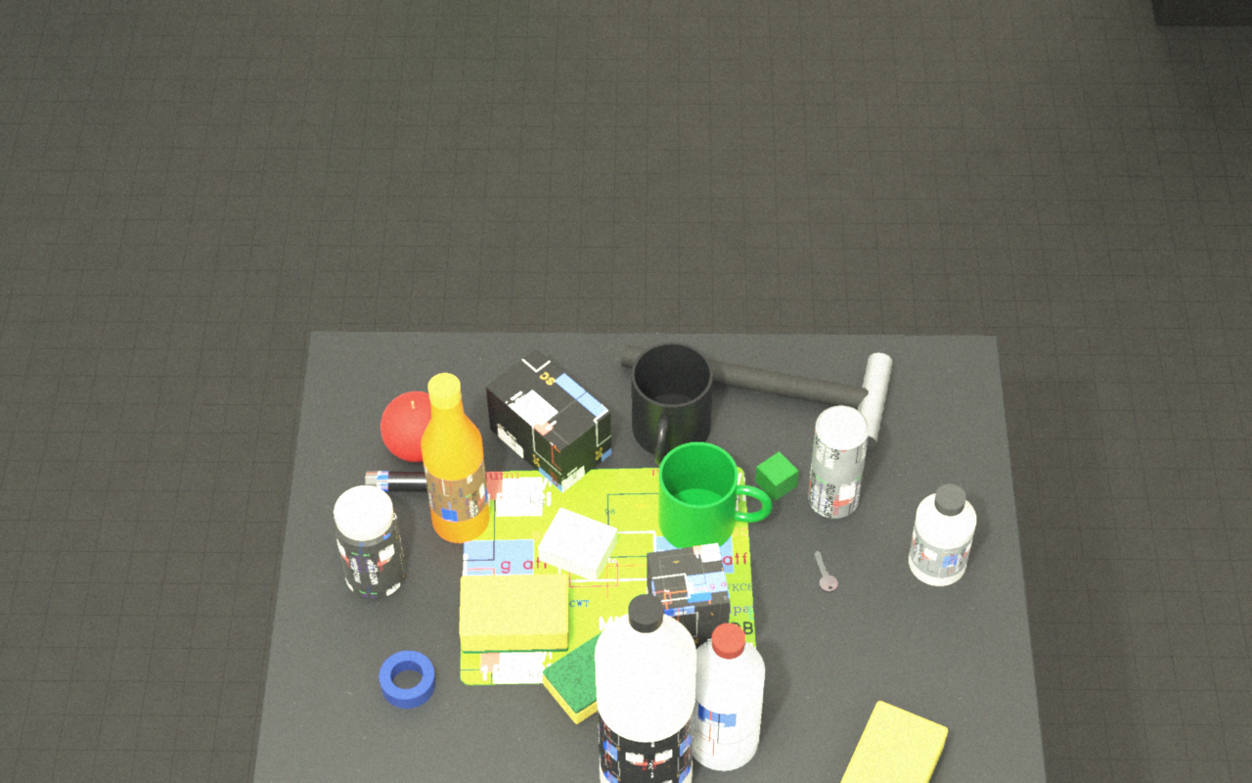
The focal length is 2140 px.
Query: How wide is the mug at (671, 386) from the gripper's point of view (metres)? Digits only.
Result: 0.08
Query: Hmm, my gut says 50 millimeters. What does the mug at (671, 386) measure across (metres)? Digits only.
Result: 0.08
